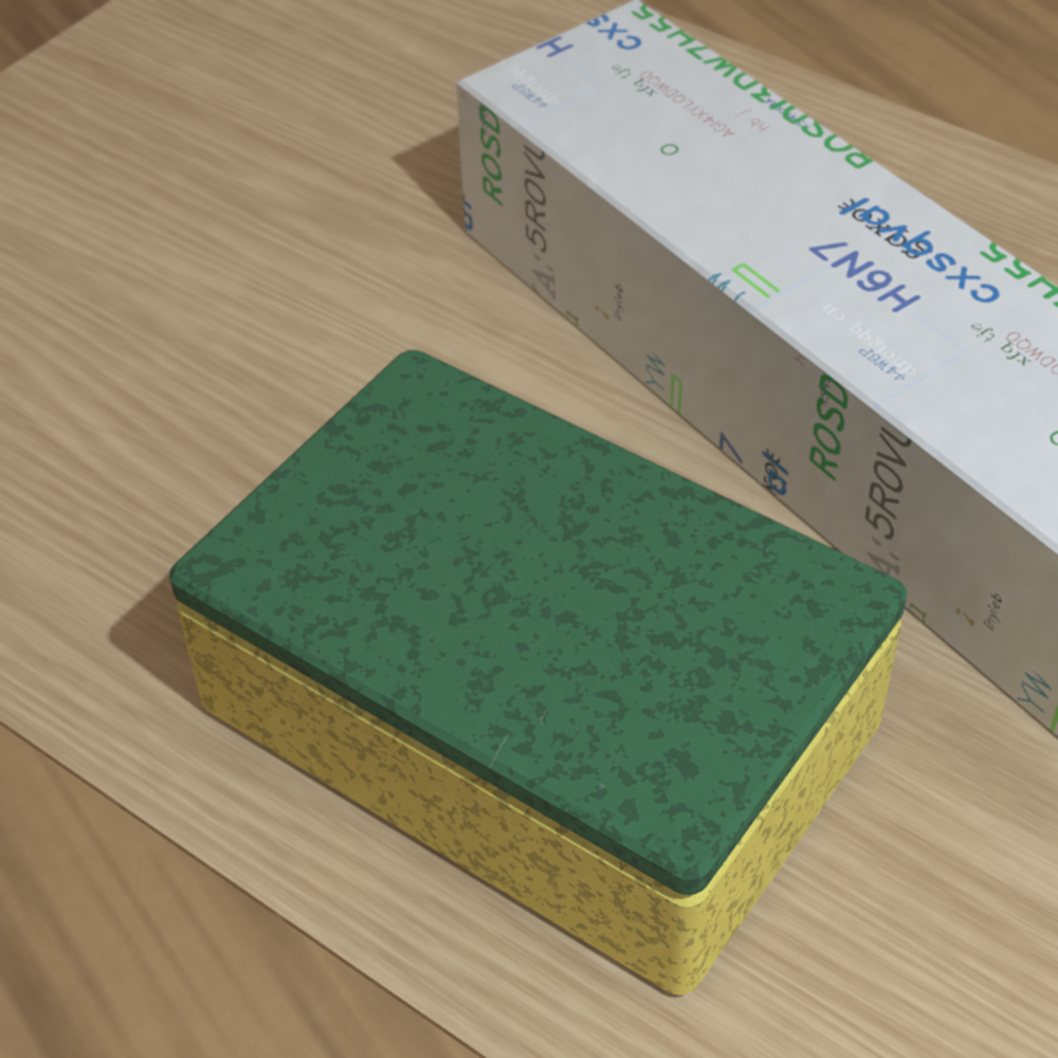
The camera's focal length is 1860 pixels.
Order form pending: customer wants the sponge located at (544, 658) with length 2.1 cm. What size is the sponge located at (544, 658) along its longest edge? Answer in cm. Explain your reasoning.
Depth ≈ 28.8 cm
Endpoints: (271, 473), (821, 809)
Size in the image = √((821 - 271)² + (809 - 473)²) = 645 px
Physical size = depth · size in the image / focal length = 28.8 · 645 / 1860 = 10.0 cm
